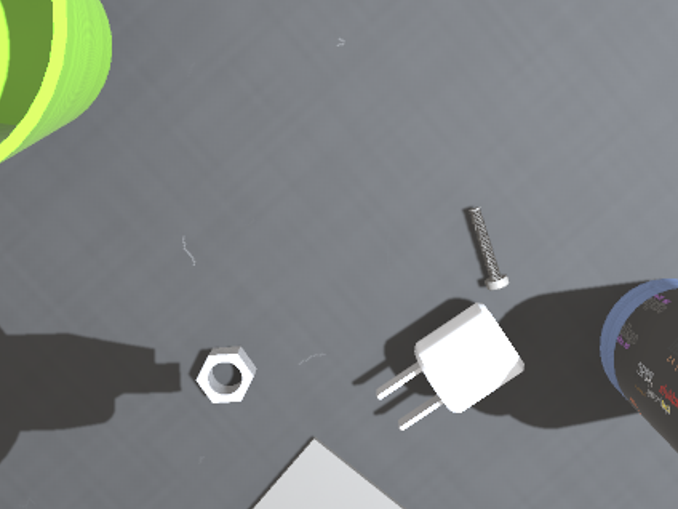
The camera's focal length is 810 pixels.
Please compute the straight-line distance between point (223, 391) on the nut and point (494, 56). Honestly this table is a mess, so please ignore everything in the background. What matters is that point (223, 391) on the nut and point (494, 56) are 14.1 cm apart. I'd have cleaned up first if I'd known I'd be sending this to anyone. Measured in 3D, the distance from point (223, 391) on the nut to point (494, 56) is 14.1 cm.
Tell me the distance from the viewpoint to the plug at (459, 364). Seen from the camera, the plug at (459, 364) lies at a depth of 24.8 cm.
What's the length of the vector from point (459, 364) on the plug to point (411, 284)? The vector from point (459, 364) on the plug to point (411, 284) has a length of 3.6 cm.
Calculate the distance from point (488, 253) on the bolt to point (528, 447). A string stretched from point (488, 253) on the bolt to point (528, 447) would measure 7.1 cm.
